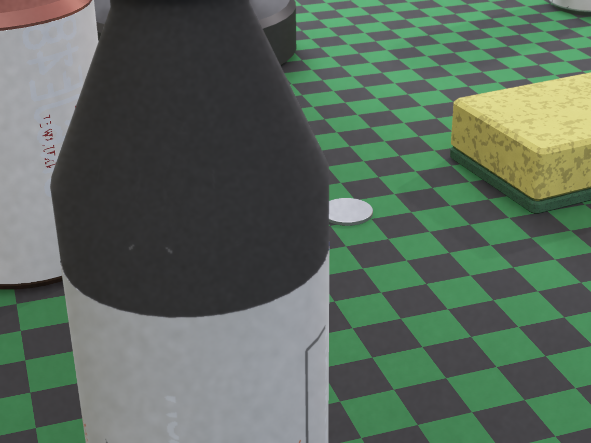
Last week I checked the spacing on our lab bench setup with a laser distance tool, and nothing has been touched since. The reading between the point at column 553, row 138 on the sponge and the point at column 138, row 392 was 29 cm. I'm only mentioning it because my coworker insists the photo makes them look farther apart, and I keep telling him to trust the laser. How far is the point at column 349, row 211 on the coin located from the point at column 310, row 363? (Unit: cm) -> 23.9
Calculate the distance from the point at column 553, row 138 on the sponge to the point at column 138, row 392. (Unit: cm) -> 29
